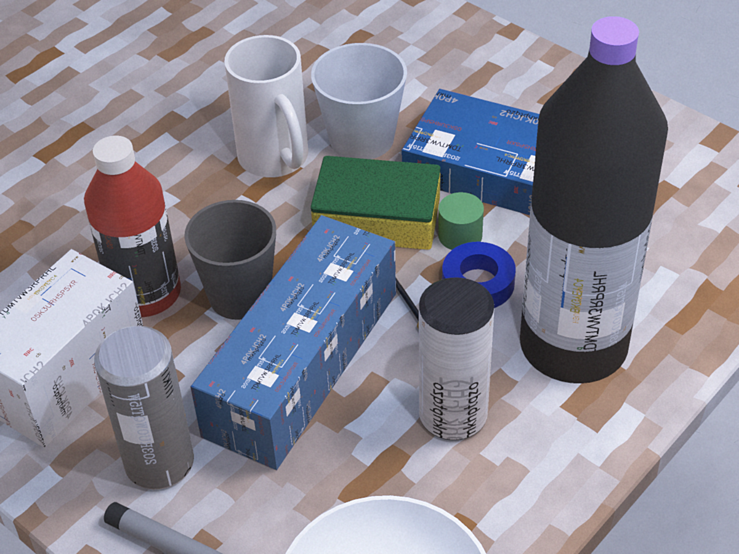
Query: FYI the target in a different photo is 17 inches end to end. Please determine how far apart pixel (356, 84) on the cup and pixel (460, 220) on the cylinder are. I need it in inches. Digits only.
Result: 7.8
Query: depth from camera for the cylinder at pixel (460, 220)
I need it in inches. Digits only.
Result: 44.8
